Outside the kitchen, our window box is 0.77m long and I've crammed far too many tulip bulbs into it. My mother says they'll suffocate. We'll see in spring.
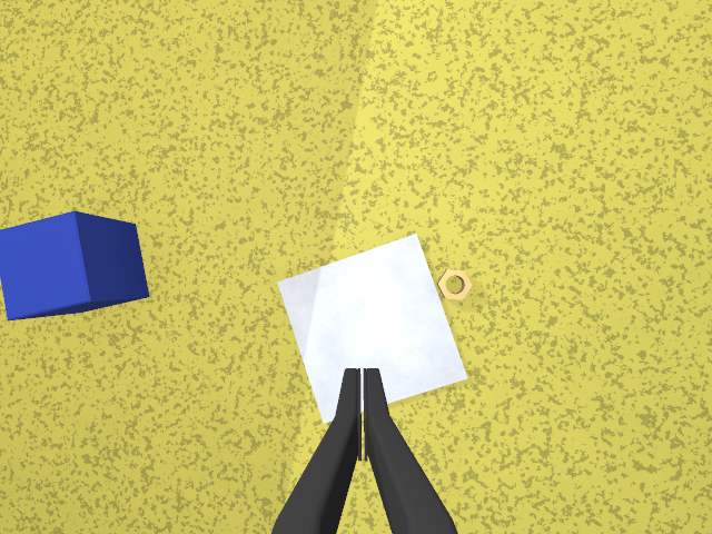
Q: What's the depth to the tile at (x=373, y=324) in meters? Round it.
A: Close to 0.26m.
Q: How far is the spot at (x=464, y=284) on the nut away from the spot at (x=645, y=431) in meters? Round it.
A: 0.15m or so.
